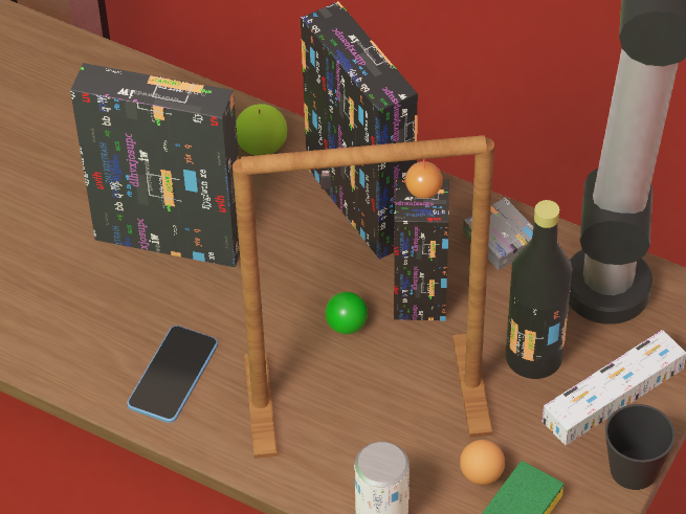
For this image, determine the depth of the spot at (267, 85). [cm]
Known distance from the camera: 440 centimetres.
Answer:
440 centimetres, going by the figure you gave.
